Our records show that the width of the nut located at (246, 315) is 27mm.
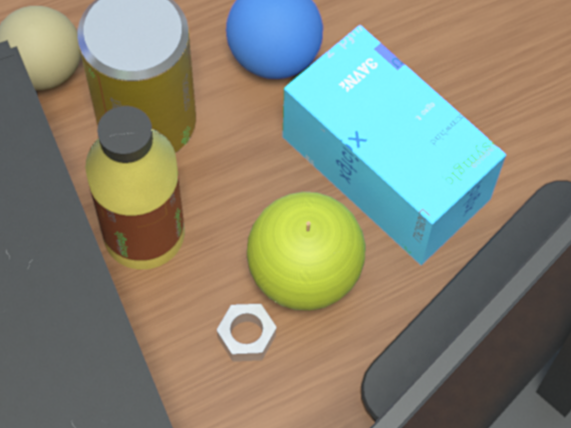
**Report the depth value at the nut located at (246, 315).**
It's 678mm away.

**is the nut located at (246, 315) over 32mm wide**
no

